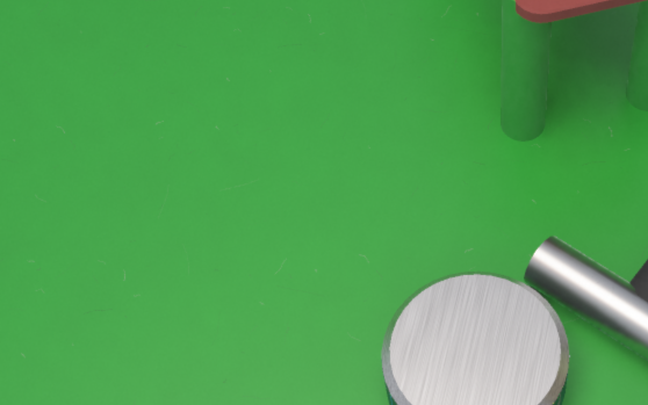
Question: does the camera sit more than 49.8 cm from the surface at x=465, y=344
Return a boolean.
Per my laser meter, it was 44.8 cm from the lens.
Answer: false

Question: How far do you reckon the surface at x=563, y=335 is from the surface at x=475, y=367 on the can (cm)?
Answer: 3.6 cm

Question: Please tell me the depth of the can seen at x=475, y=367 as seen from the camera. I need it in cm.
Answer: 44.2 cm

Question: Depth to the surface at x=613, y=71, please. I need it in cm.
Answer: 54.4 cm

